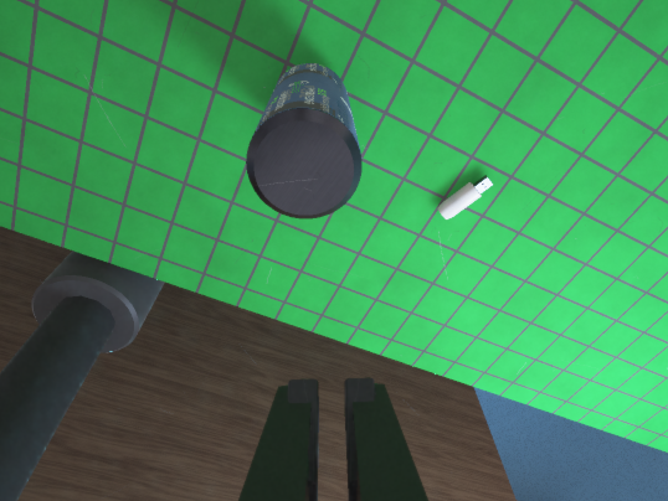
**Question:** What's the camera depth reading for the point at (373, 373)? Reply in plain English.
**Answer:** Measured from the camera, the point at (373, 373) is 893mm away.

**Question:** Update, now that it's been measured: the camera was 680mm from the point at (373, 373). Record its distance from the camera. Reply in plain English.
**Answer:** The distance between the lens and the point at (373, 373) is 680mm.

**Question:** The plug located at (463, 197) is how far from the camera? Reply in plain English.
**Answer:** The z-distance from the camera to the plug located at (463, 197) is 257mm.

